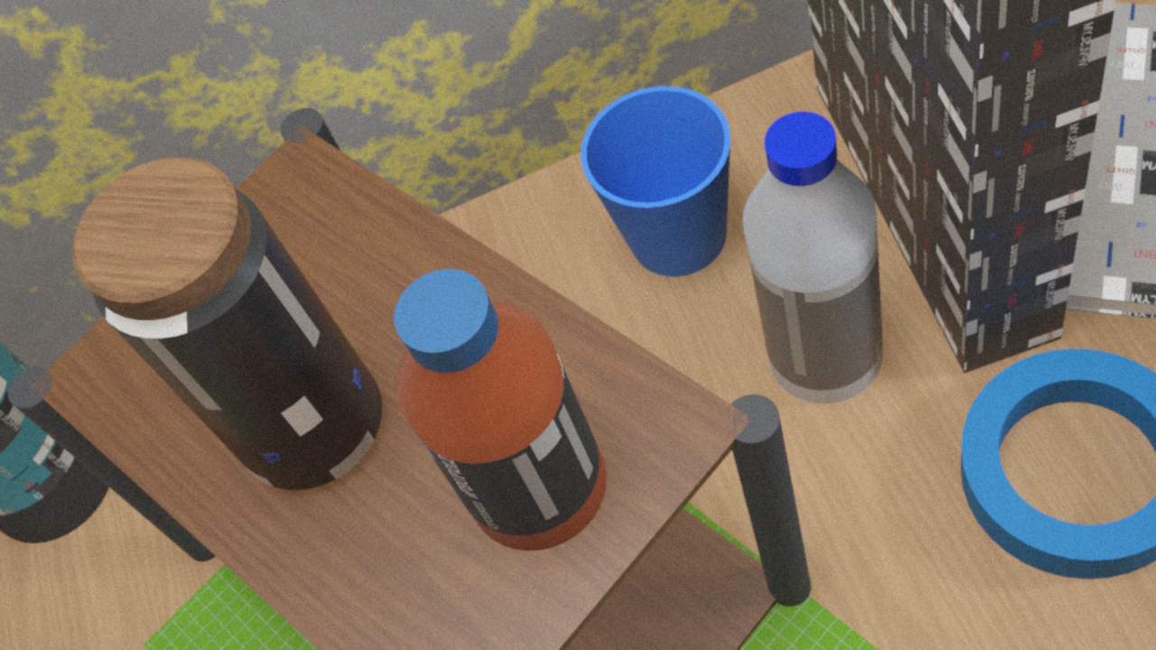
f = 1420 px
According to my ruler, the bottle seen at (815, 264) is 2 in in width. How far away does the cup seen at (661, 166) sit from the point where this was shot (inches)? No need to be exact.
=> ~28 in
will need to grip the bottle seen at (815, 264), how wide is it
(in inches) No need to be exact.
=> 2 in
